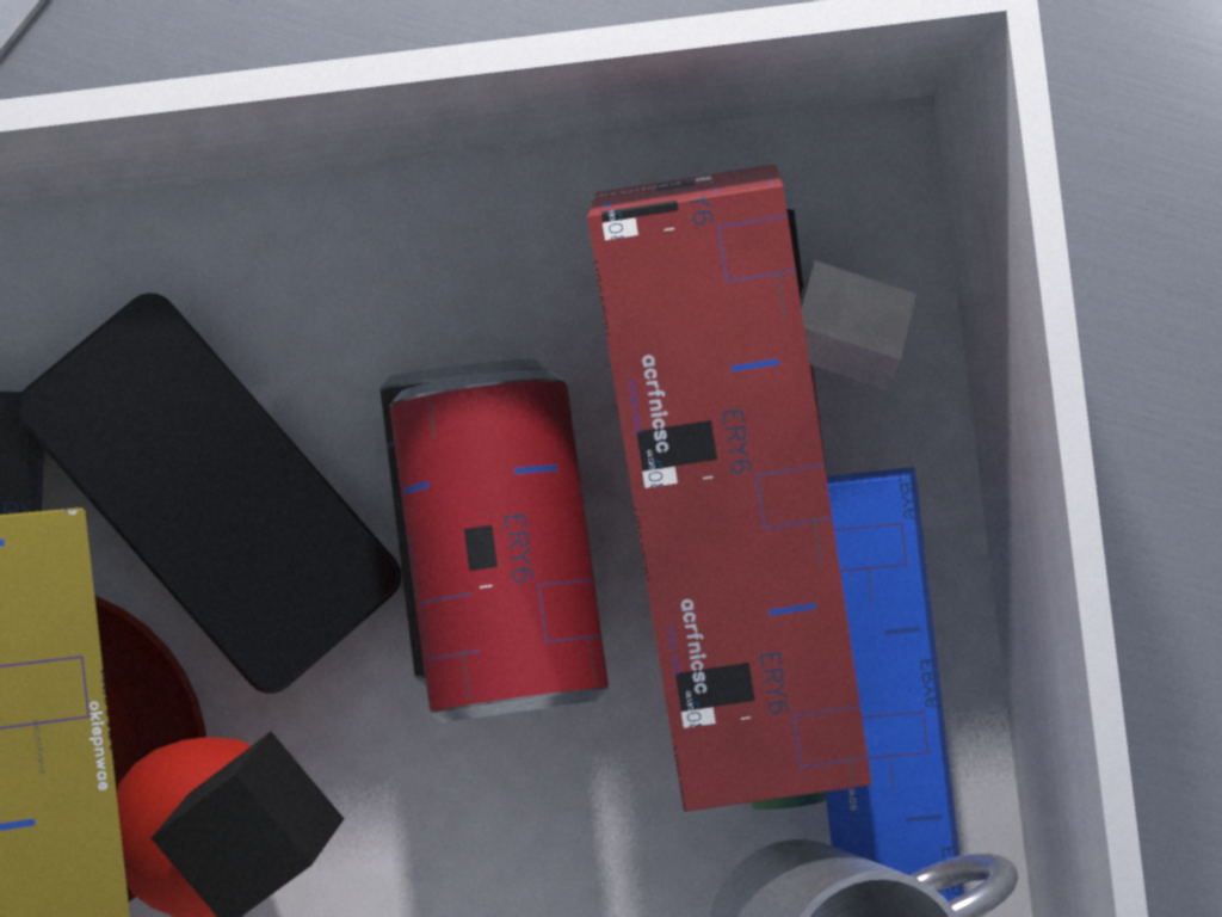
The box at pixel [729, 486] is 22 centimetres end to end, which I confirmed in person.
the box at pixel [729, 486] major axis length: 22 centimetres
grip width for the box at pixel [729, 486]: 6.7 centimetres
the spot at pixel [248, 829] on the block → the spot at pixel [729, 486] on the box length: 21.2 centimetres
